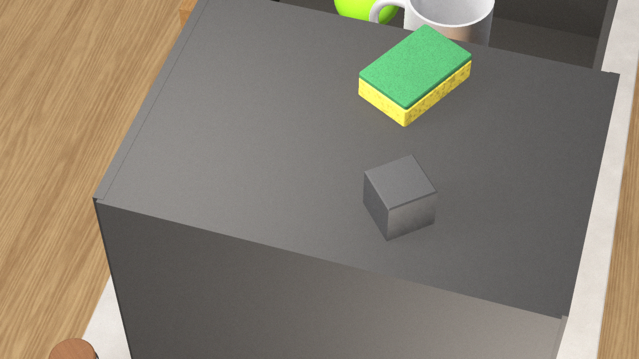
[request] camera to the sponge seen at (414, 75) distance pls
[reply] 105.6 cm, roughly.
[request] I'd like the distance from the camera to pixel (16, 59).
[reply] 320.5 cm, roughly.
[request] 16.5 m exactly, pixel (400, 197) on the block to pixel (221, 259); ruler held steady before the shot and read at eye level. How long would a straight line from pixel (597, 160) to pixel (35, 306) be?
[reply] Estimated: 192.8 cm.
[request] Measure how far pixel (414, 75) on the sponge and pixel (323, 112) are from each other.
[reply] Roughly 8.6 cm in a straight line.
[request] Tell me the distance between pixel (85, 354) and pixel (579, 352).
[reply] approx 62.4 cm
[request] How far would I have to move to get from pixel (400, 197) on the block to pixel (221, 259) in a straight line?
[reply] 16.5 m can't be right. It looks like about 16.5 cm.
